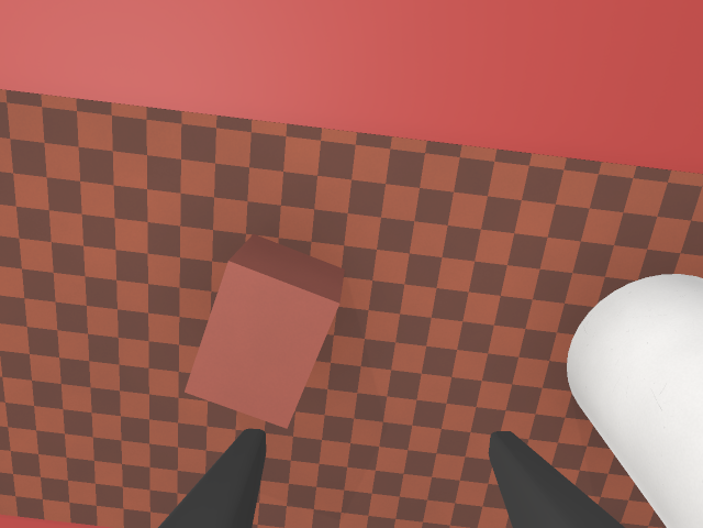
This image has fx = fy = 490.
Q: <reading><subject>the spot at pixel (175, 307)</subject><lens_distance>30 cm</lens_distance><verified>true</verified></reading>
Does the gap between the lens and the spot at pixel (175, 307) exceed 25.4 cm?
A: Yes.
